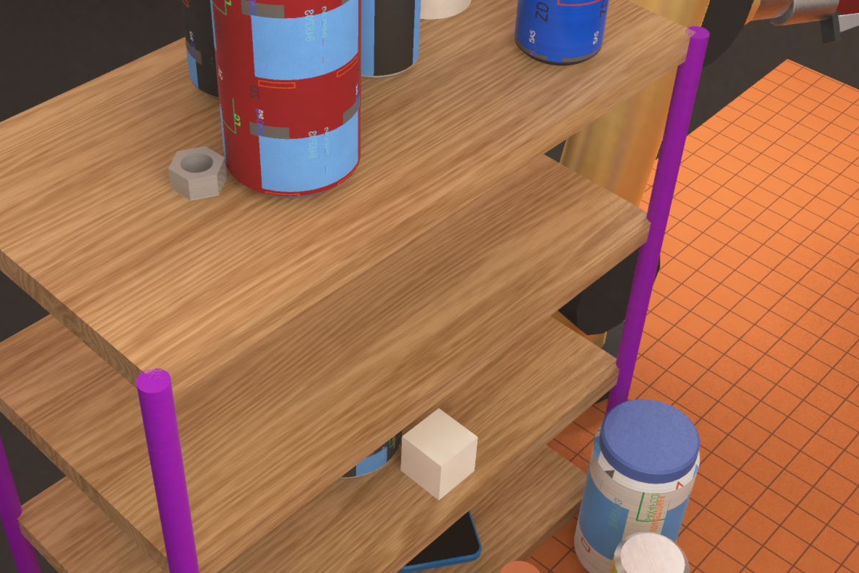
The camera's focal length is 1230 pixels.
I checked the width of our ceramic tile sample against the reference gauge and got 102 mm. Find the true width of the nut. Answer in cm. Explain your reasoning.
Depth ≈ 62.8 cm
Endpoints: (169, 178), (225, 168)
Apparent size = √((225 - 169)² + (178 - 168)²) = 57 px
Physical size = depth × apparent size / focal length = 62.8 × 57 / 1230 = 2.9 cm
